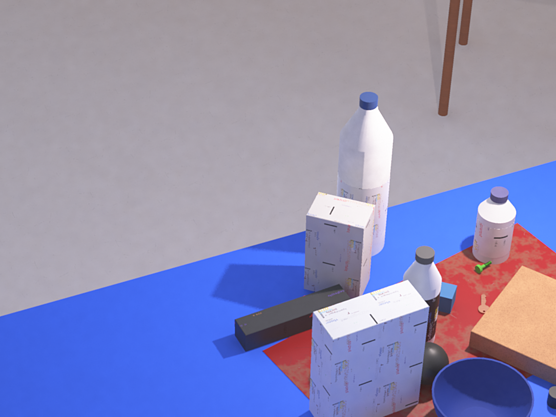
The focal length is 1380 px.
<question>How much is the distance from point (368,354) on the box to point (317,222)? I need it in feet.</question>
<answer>1</answer>
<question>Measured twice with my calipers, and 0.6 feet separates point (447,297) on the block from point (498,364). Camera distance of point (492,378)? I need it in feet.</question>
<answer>6.8</answer>
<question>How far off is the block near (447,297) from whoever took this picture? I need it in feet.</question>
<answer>7.2</answer>
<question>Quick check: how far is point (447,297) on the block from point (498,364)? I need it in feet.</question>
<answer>0.6</answer>
